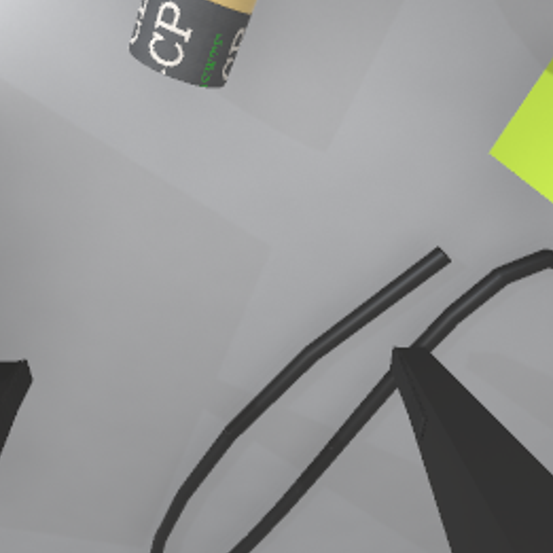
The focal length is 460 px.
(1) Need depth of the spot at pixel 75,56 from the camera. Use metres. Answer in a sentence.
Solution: It's 0.094 metres away.
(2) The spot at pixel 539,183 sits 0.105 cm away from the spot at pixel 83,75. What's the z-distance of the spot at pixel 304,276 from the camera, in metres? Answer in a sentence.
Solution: I'd estimate 0.138 metres.
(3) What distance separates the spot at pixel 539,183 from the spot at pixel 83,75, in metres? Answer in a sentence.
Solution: That 0.105 cm doesn't fit this picture. I'd estimate 0.105 metres.
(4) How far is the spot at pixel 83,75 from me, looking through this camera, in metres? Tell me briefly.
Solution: Approximately 0.097 metres.
